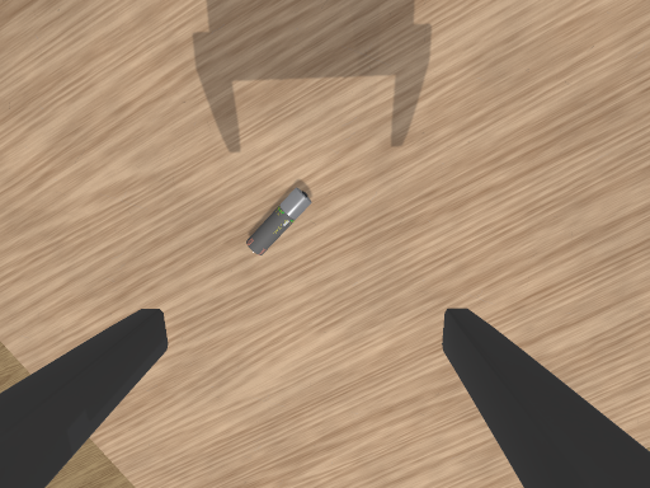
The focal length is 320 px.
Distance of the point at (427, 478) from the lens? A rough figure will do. Around 28 cm.
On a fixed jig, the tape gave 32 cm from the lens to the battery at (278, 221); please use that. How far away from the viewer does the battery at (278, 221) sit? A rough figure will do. 32 cm.
